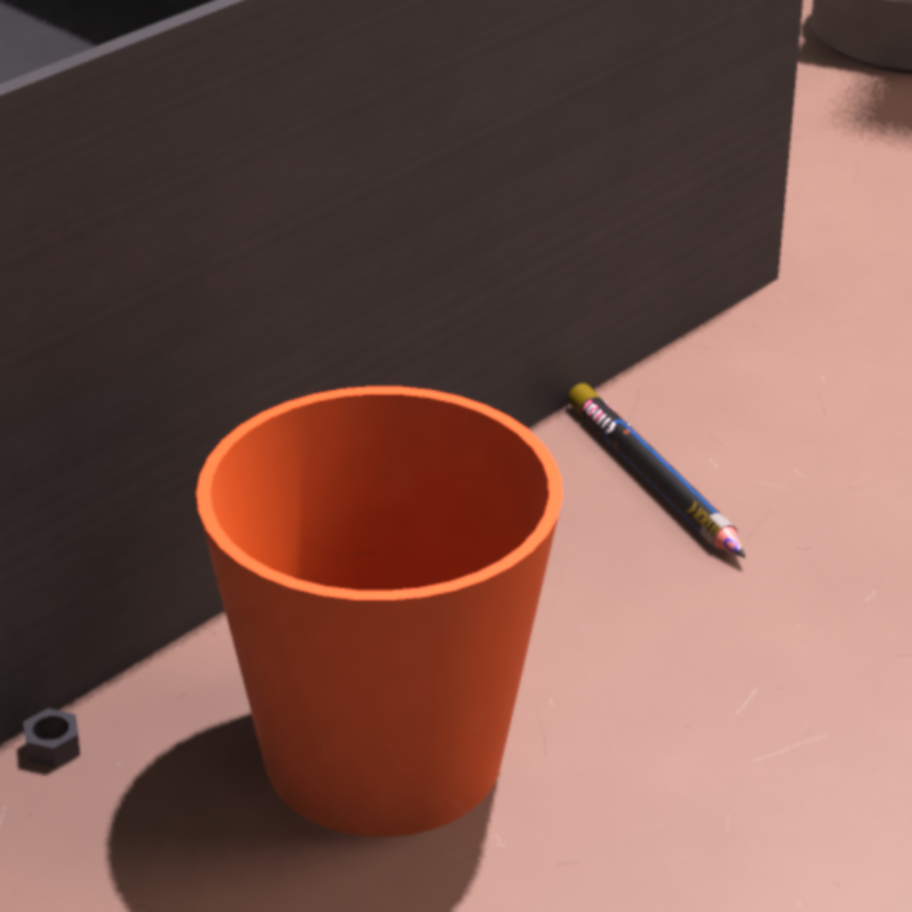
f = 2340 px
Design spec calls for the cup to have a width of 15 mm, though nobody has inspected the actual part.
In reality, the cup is 72 mm wide.
